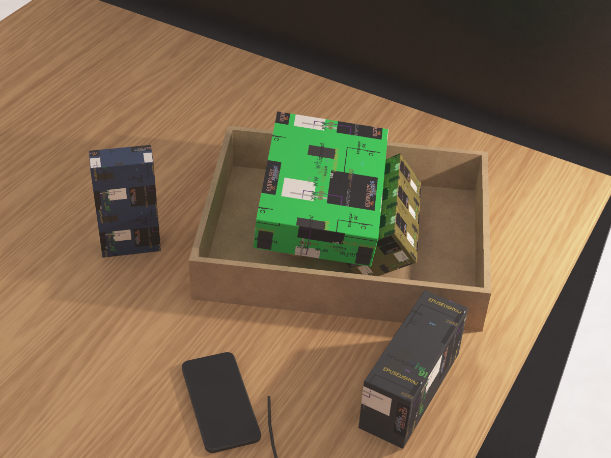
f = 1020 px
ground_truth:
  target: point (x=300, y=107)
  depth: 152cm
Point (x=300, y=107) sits 152cm from the camera.
